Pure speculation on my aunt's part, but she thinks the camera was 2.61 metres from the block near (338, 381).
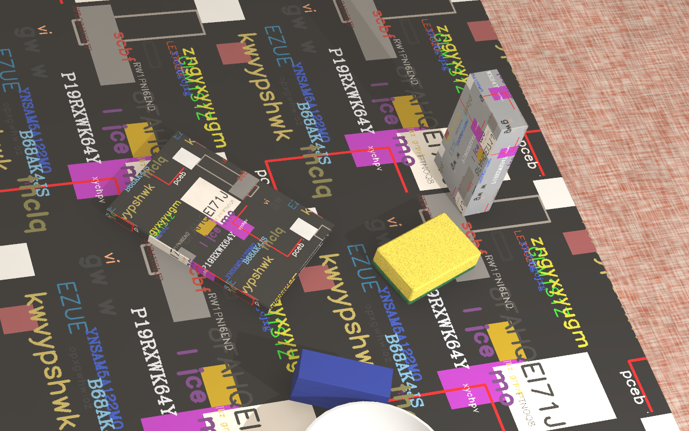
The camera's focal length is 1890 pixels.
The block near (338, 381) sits 2.08 metres from the camera.
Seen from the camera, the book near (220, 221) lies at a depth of 2.22 metres.
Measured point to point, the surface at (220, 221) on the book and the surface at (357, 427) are 0.31 metres apart.
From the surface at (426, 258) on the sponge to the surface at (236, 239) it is 0.22 metres.
